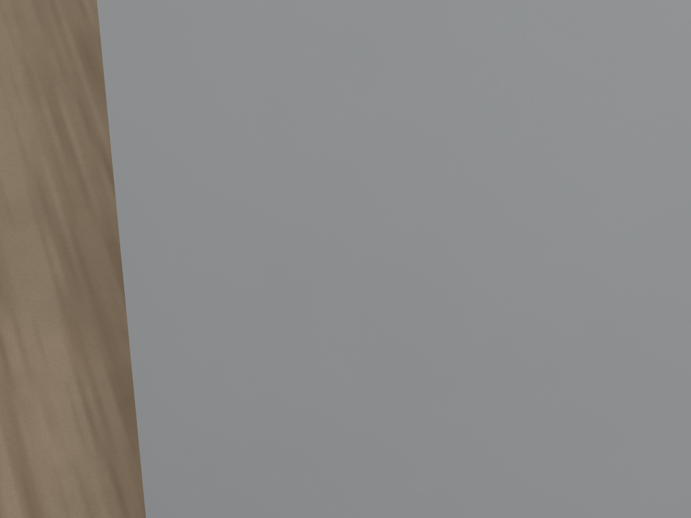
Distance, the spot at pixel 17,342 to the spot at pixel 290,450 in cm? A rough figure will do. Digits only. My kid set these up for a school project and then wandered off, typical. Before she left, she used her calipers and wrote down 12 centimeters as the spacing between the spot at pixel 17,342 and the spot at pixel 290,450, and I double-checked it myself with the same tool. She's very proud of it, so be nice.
12
